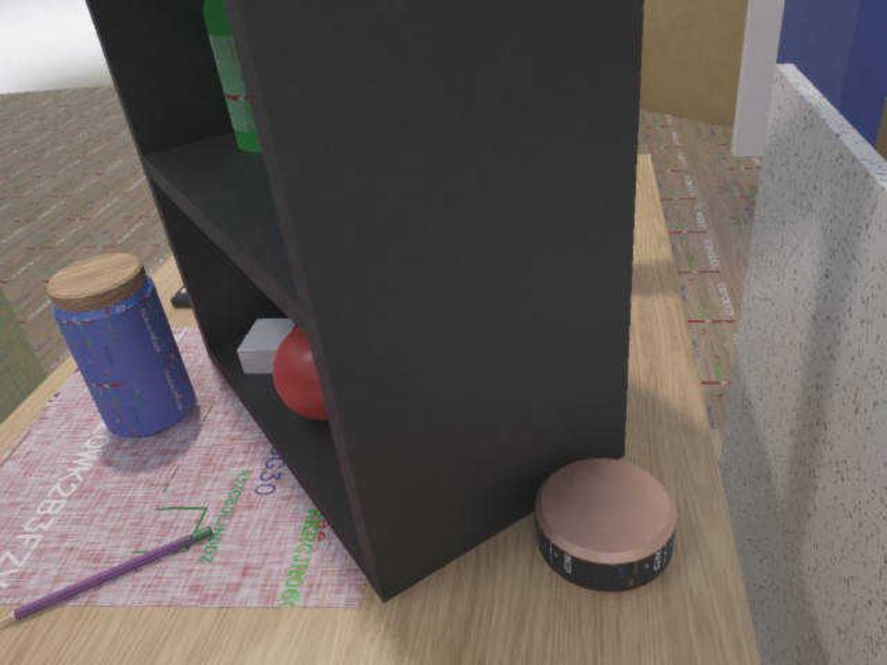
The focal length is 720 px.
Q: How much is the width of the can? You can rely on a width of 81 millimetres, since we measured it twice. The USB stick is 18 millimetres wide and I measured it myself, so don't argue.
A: 81 millimetres
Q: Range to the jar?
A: 546 millimetres
